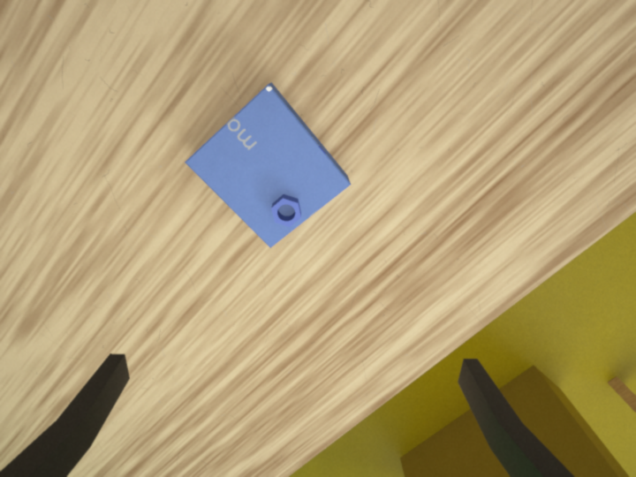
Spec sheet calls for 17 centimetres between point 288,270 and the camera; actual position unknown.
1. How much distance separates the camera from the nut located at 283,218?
Around 23.1 centimetres.
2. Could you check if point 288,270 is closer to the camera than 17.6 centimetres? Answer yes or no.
No.
